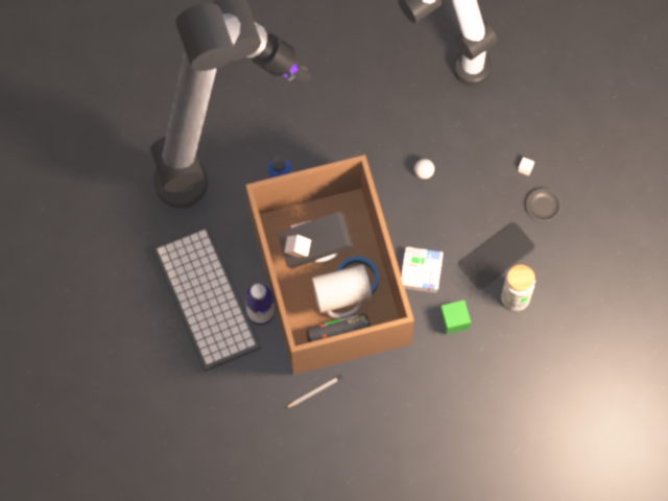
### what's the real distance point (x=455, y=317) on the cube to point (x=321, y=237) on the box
0.33 m

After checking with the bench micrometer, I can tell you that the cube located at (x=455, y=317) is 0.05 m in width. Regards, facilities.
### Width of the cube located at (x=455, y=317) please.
0.05 m

